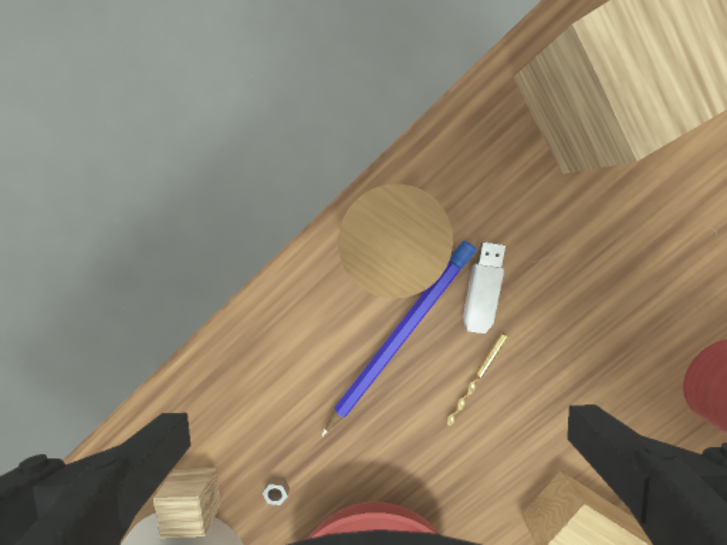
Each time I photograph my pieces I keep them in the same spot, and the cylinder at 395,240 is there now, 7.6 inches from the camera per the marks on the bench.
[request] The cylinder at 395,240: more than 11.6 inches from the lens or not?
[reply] No.
